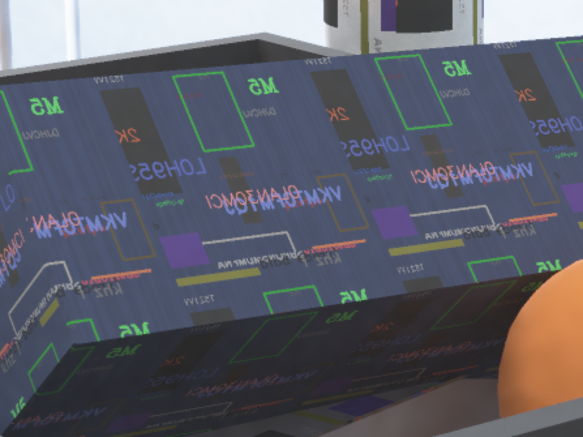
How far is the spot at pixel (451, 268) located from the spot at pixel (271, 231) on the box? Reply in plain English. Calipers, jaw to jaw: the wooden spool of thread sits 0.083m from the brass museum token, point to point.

A string stretched from the spot at pixel (271, 231) on the box to the spot at pixel (451, 268) would measure 0.05m.

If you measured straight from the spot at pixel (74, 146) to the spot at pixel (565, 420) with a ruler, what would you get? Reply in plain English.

The Euclidean distance from the spot at pixel (74, 146) to the spot at pixel (565, 420) measures 0.15m.

